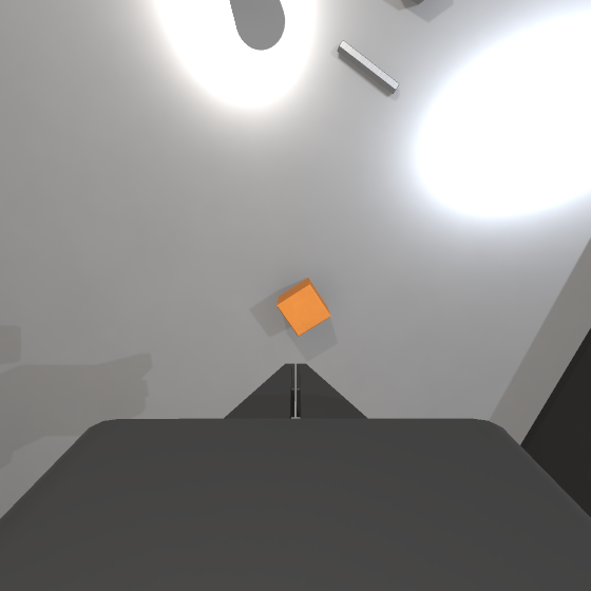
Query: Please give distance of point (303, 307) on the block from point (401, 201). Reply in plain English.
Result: Straight line: 139mm.
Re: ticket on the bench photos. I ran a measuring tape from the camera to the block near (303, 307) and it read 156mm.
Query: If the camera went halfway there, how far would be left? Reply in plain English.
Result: Going by the figure you gave, it's 78mm.
